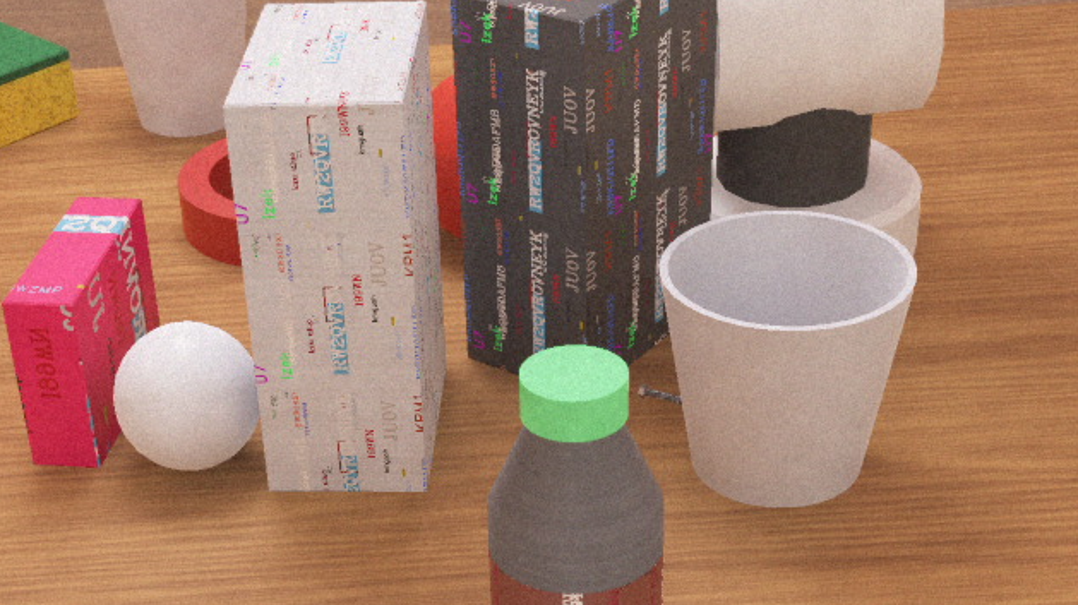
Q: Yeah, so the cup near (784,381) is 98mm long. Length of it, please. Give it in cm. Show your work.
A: True size = 9.8 cm, as given
No estimate is needed, so the answer is 9.8 cm.
